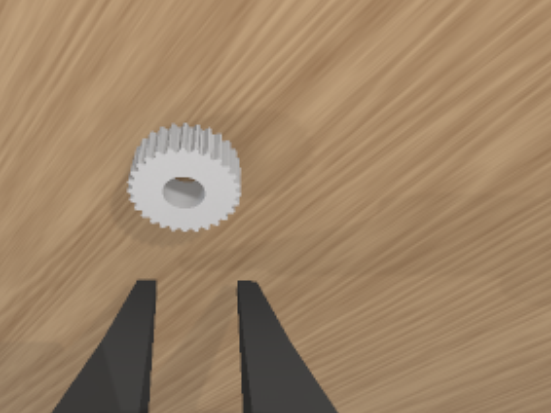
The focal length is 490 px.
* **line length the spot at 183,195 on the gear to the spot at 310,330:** 7.6cm
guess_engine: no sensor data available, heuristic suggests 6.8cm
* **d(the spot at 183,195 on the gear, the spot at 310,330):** 7.6cm
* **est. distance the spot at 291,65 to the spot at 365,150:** 3cm
